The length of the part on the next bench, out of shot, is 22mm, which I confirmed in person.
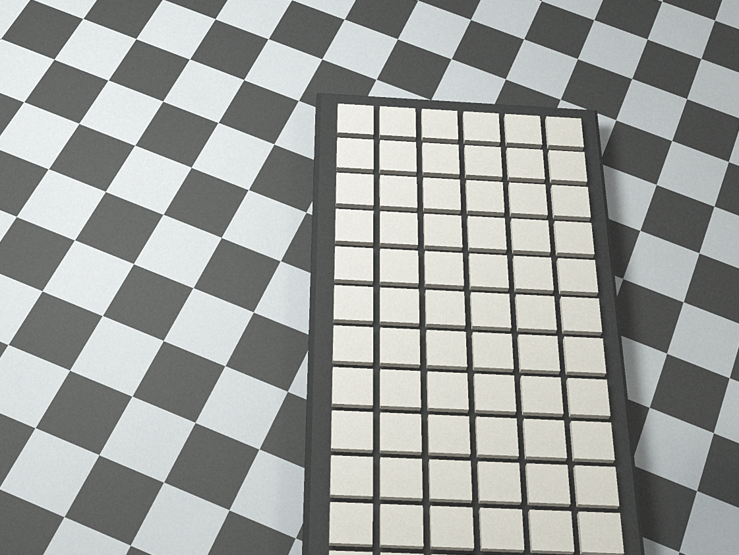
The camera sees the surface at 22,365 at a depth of 543mm.
